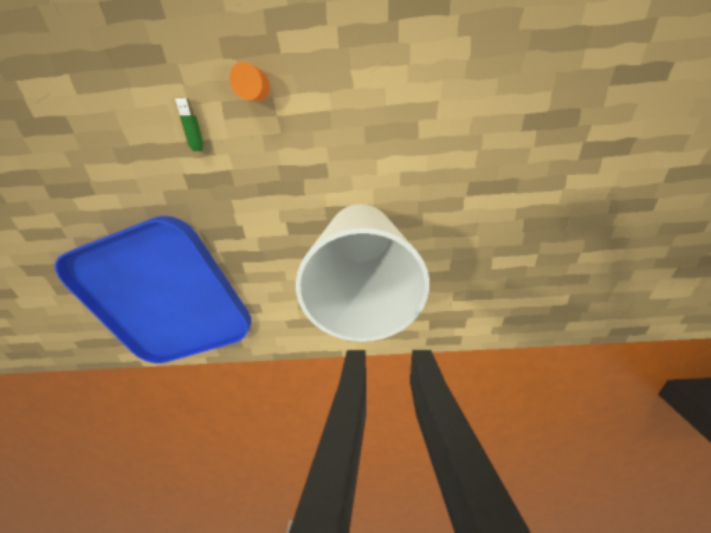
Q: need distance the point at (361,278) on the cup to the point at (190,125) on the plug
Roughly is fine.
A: My estimate is 19 centimeters.
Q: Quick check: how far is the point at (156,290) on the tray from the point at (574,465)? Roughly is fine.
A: ~237 centimeters
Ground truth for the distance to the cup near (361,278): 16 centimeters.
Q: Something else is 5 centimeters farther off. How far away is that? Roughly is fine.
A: That would be 21 centimeters.
